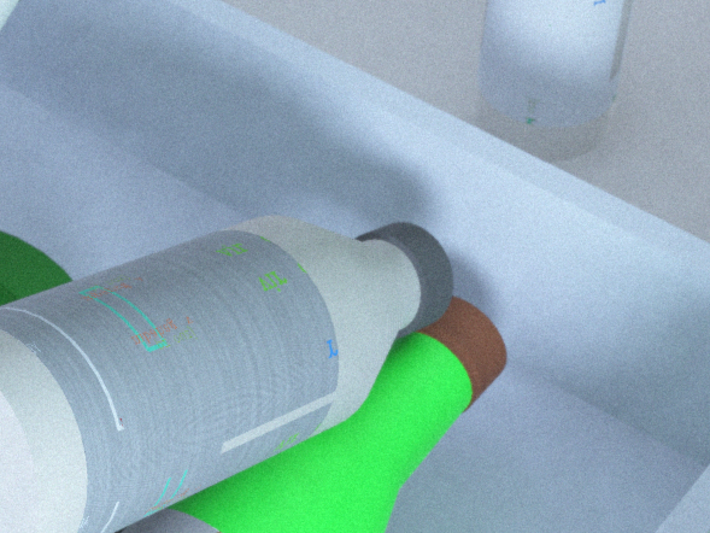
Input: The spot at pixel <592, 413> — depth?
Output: 65.5 centimeters
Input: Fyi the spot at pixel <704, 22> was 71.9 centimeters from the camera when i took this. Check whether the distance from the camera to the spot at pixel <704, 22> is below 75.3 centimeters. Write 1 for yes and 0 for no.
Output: 1
